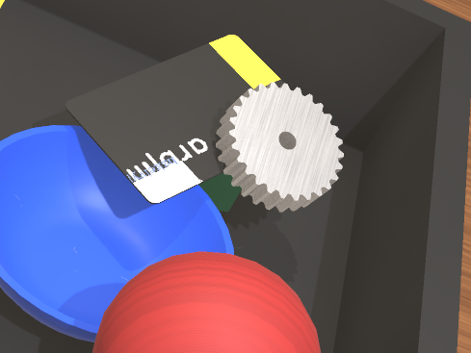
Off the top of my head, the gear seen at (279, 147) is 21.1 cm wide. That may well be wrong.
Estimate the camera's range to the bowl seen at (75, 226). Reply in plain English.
Depth: 46.8 cm.

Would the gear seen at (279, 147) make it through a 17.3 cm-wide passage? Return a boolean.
true

